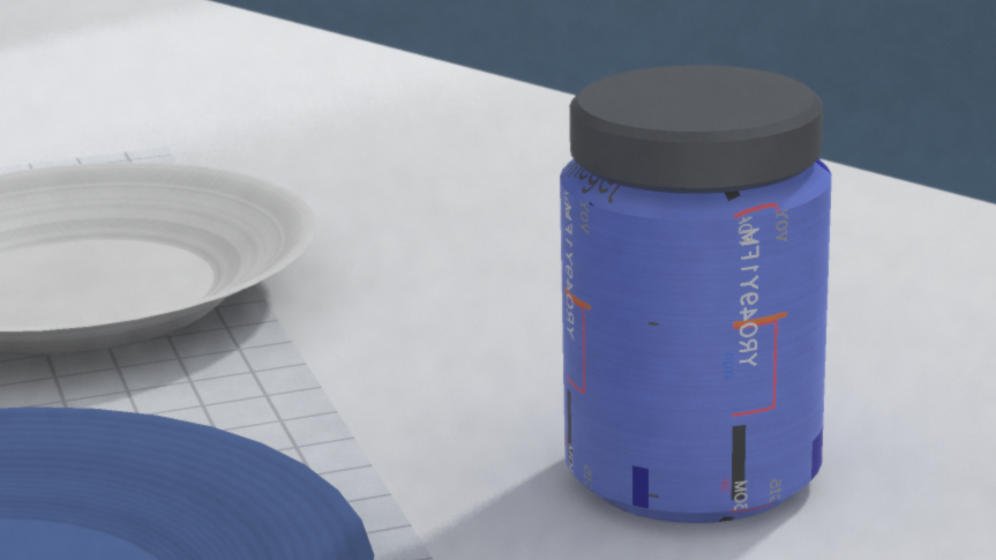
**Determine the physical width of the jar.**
roughly 6.5 cm

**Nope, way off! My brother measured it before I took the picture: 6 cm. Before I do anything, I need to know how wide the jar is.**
6 cm

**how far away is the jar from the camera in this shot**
The depth is 46.1 cm.

